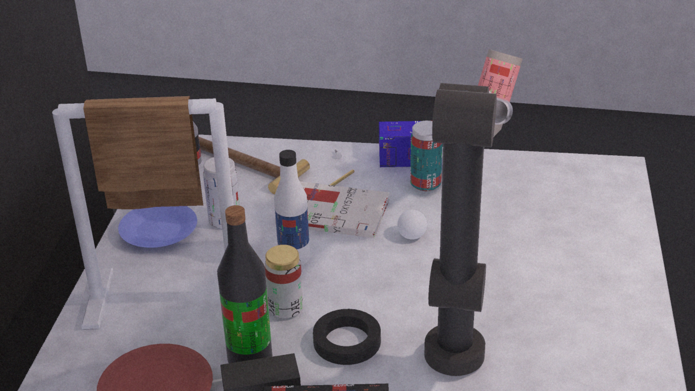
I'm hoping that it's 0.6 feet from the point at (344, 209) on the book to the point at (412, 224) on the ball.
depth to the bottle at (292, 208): 6.2 feet
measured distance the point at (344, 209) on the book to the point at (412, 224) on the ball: 0.5 feet
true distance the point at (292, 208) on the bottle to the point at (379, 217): 0.8 feet
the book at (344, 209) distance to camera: 6.9 feet
